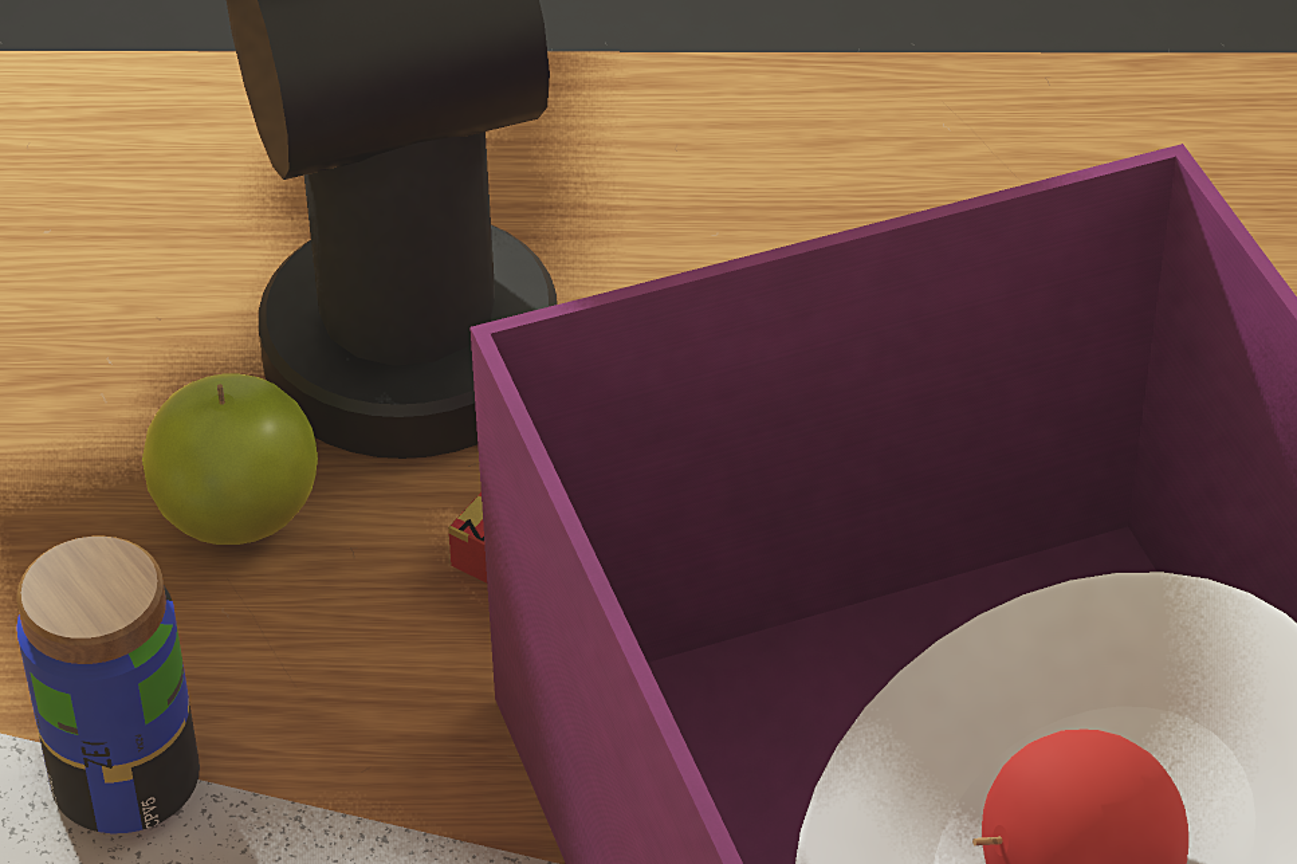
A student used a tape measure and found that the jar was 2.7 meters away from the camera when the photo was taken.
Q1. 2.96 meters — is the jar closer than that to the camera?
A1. Yes

